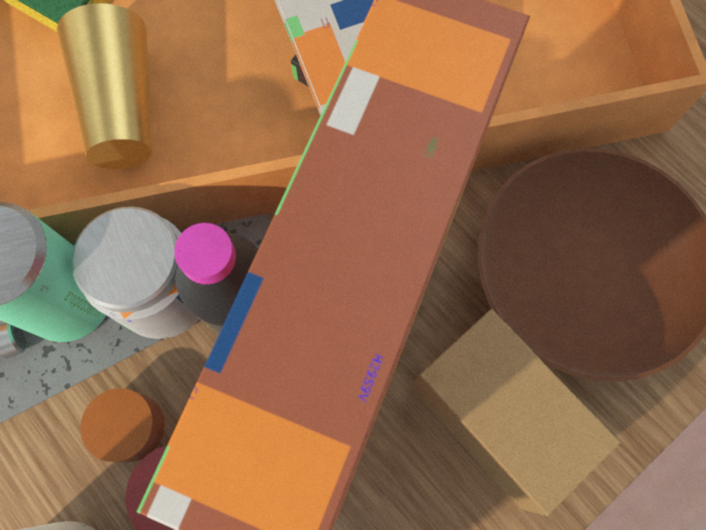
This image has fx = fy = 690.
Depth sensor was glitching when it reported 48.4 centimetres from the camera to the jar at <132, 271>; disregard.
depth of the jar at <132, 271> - 43.1 centimetres
